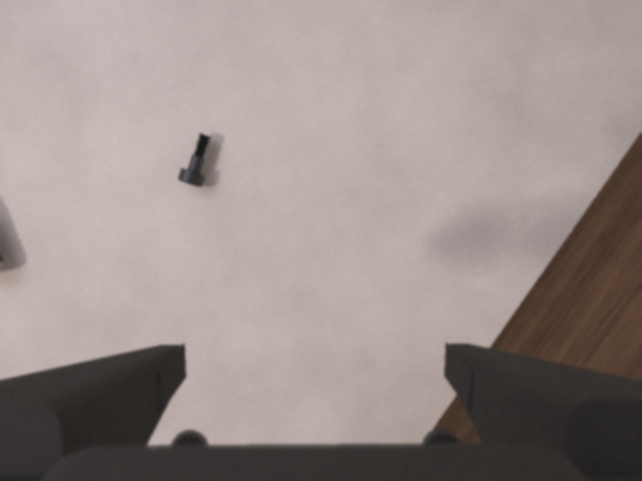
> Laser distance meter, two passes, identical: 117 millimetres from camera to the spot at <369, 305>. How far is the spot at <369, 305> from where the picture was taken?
117 millimetres
